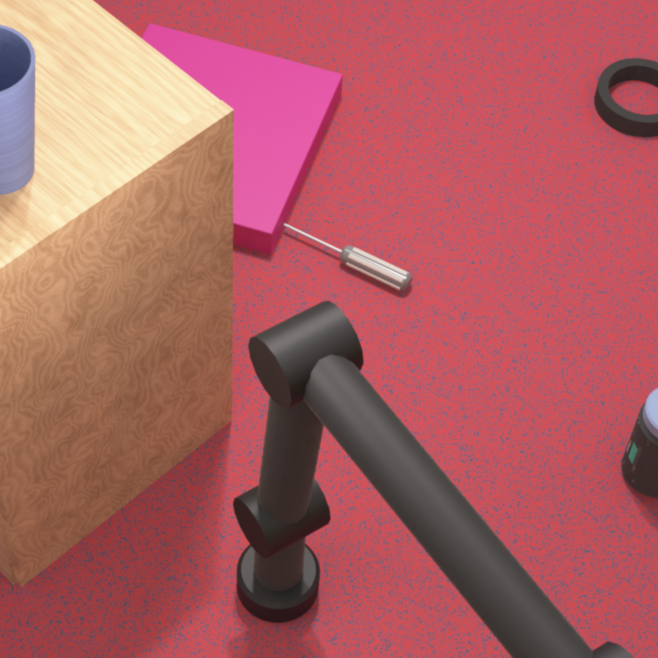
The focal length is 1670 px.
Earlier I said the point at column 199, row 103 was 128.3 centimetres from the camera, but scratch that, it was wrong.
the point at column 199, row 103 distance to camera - 127.1 centimetres.
